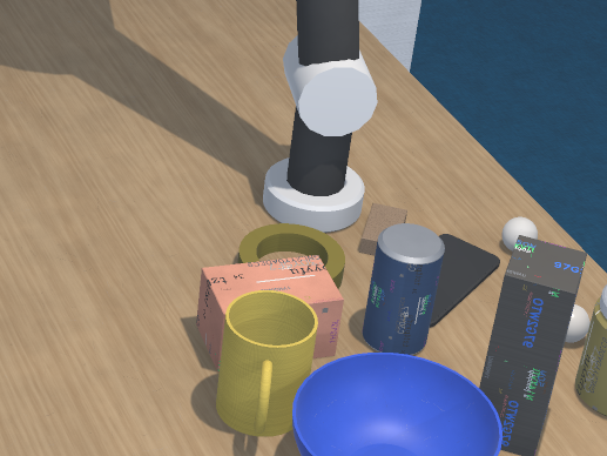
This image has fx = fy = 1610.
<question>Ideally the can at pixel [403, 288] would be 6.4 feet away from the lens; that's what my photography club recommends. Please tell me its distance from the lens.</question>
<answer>Roughly 5.1 feet.</answer>
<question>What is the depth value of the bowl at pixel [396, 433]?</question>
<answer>4.9 feet from the camera.</answer>
